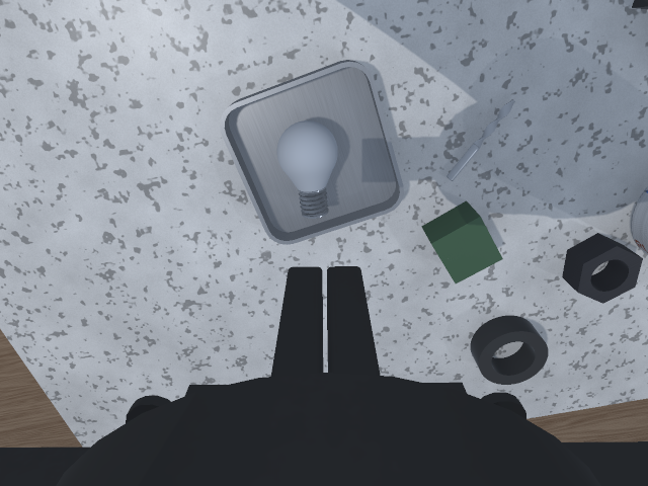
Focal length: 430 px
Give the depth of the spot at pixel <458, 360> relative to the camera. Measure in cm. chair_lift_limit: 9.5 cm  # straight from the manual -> 33.9 cm.
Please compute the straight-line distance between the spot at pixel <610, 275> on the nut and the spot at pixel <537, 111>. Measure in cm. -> 13.1 cm.
